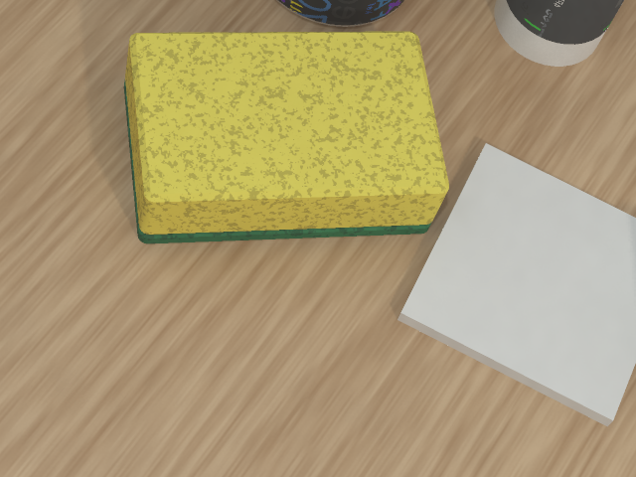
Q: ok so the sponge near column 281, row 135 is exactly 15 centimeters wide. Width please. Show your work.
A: Actual size = 15.0 cm (your figure)
No estimate is needed, so the answer is 15.0 cm.
